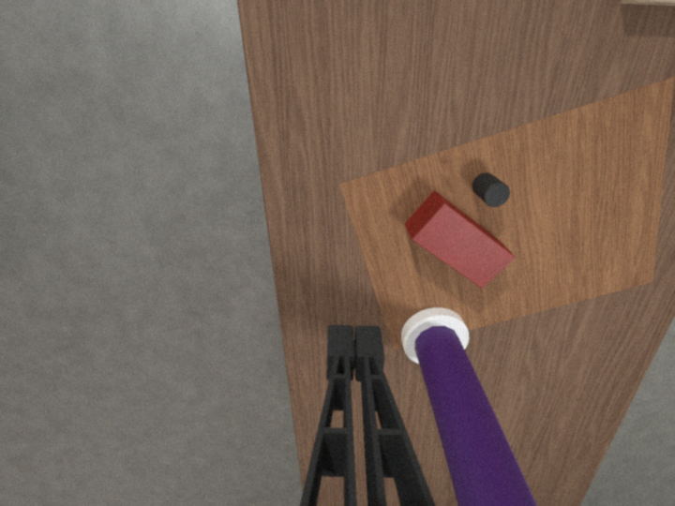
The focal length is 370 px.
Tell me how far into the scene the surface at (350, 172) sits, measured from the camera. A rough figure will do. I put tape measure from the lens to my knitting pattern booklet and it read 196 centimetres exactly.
In camera coordinates, the surface at (350, 172) has a depth of 41 centimetres.
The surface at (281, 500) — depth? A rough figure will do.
The surface at (281, 500) sits 178 centimetres from the camera.
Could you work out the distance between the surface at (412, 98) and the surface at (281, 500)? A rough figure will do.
In the real scene, the surface at (412, 98) and the surface at (281, 500) are separated by 197 centimetres, point to point.
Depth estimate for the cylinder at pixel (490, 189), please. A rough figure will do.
Relative to the camera, the cylinder at pixel (490, 189) sits at a depth of 39 centimetres.
